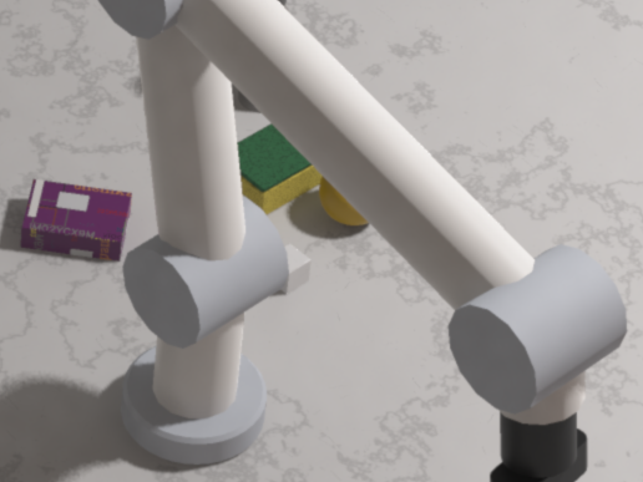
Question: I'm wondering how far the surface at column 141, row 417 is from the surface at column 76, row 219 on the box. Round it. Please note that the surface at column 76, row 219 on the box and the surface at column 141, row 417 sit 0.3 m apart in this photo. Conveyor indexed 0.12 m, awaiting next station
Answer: 0.3 m.

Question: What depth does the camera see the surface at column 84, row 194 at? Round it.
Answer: 5 m.

